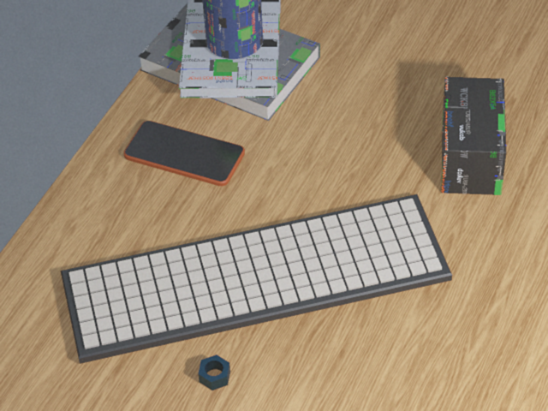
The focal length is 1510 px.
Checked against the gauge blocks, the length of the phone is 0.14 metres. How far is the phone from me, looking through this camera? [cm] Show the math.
Physical span = 14.0 cm (given)
Opposite edges: (132, 138), (236, 167)
Apparent span = √((236 − 132)² + (167 − 138)²) = 108 px
Distance from the camera = focal length × physical span / apparent span = 1510 × 14.0 / 108 = 195.7 cm
